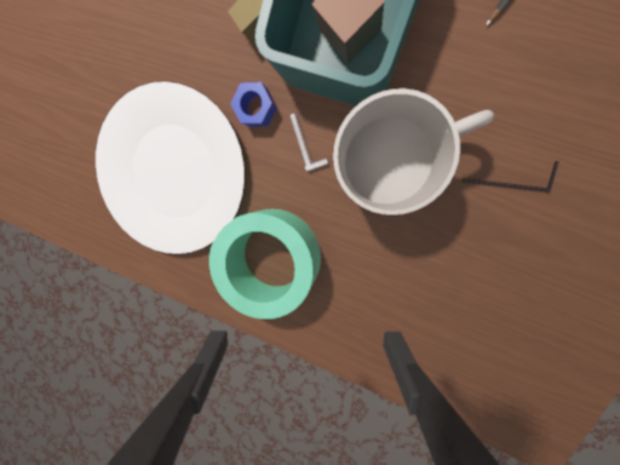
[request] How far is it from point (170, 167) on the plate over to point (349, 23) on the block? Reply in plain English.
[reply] About 24.4 centimeters.
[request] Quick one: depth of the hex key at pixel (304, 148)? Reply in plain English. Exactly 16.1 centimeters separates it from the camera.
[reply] Depth: 16.1 centimeters.
